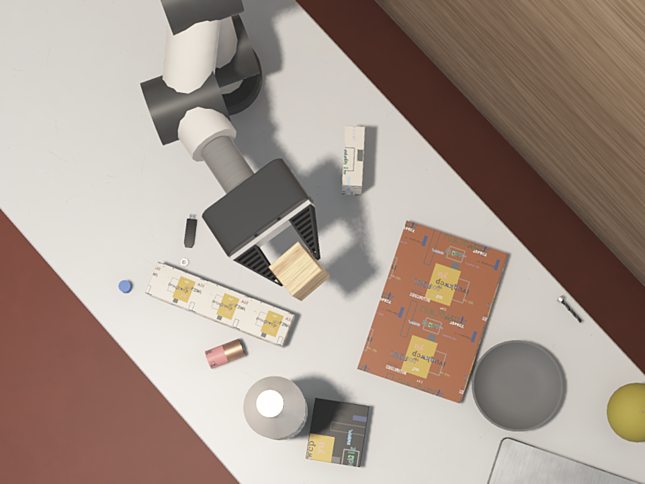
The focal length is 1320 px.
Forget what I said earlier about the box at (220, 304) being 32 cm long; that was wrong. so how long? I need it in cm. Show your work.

Depth ≈ 178.1 cm
Opposite edges: (151, 277), (289, 331)
Size in the image = √((289 - 151)² + (331 - 277)²) = 148 px
Physical size = depth · size in the image / focal length = 178.1 · 148 / 1320 = 20.0 cm
